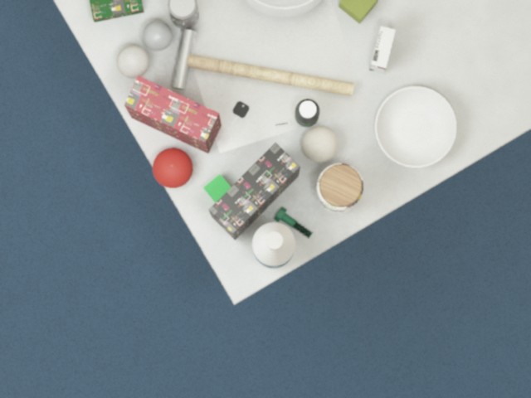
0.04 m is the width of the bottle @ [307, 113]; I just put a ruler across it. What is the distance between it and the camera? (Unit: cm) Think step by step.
True size: about 4.0 cm (as stated)
Edges: (295, 110), (318, 115)
Apparent size = sqrt((318 - 295)^2 + (115 - 110)^2) = 24 px
Focal length: about 2140 px
Depth = focal length * true size / apparent size = 2140 * 4.0 / 24 = 356.7 cm
